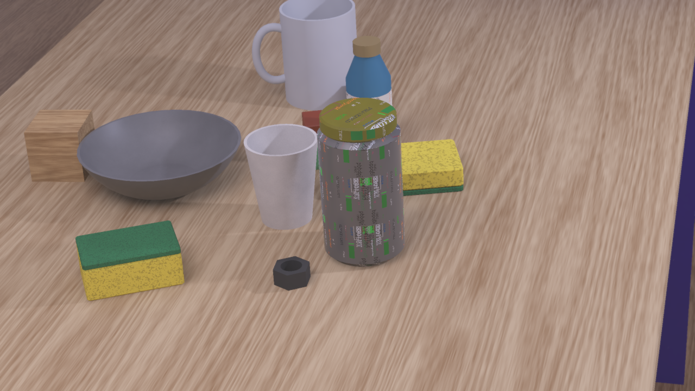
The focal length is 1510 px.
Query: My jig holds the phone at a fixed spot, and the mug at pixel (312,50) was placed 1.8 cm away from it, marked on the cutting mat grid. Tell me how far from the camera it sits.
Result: 1.8 cm can't be right. It looks like about 1.76 meters.
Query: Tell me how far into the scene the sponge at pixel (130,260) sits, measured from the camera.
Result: 1.43 meters
